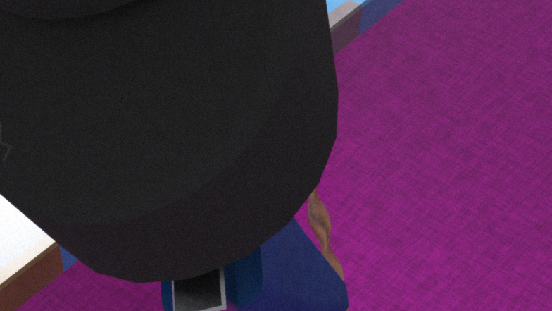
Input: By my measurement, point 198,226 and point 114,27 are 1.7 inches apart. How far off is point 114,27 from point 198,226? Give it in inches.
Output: 1.7
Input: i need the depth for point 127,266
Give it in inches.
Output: 9.7
